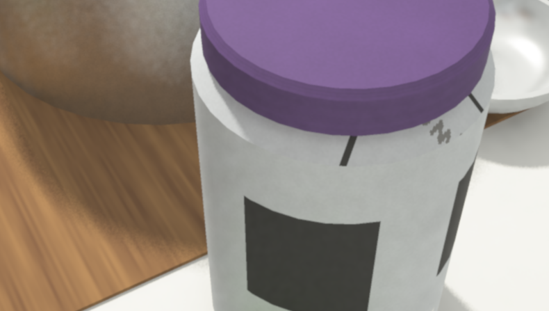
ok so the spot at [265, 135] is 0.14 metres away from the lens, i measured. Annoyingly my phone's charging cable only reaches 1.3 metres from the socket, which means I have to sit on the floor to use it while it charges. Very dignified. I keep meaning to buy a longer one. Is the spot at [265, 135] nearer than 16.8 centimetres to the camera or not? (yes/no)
Yes
